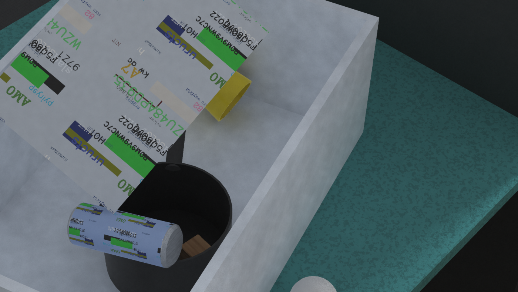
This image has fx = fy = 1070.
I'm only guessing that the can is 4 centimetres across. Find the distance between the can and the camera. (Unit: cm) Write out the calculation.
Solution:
True size ≈ 5.2 cm
Edge pixels: (119, 256), (130, 213)
Size in pixels = √((130 − 119)² + (256 − 213)²) = 44 px
Depth = focal length × true size ÷ size in pixels = 1070 × 5.2 ÷ 44 = 126.5 cm
